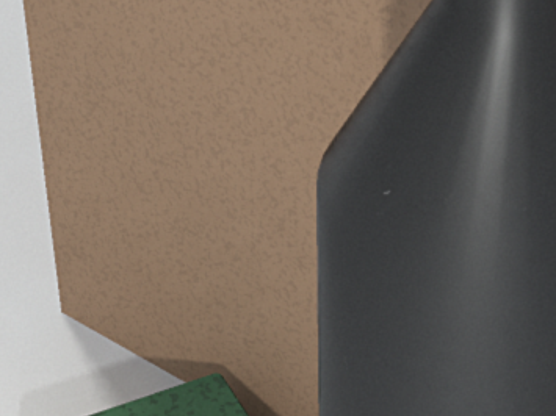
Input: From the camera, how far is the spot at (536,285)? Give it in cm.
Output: Roughly 41.8 cm
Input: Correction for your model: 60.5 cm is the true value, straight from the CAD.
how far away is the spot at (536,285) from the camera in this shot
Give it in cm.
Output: 60.5 cm
